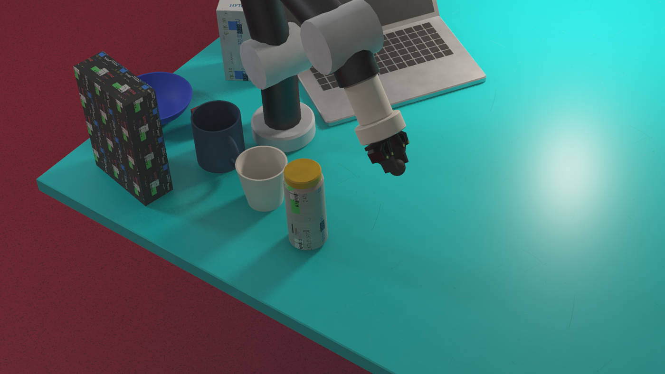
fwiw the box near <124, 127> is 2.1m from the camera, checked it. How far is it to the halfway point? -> Going by the figure you gave, it's 1.05m.
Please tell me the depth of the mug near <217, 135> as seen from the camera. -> The camera is 2.2m from the mug near <217, 135>.
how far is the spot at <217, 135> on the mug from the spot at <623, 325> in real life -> It comes to 0.74m.
